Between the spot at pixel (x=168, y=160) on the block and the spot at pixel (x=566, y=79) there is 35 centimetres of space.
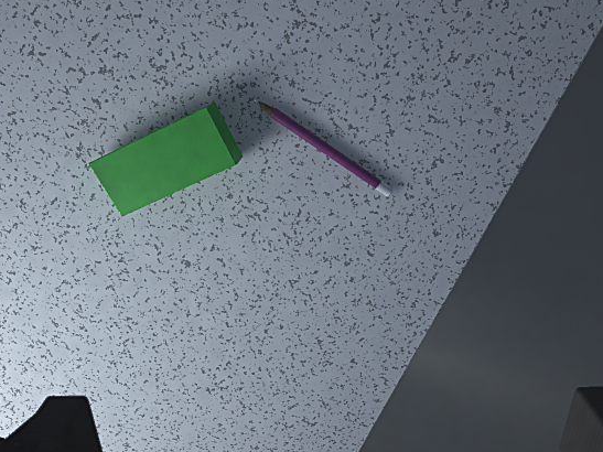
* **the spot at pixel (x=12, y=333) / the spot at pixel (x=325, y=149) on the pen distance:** 39 centimetres
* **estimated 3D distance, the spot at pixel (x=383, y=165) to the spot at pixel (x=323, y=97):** 8 centimetres
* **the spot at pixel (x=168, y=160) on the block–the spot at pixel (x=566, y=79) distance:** 35 centimetres
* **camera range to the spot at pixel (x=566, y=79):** 38 centimetres
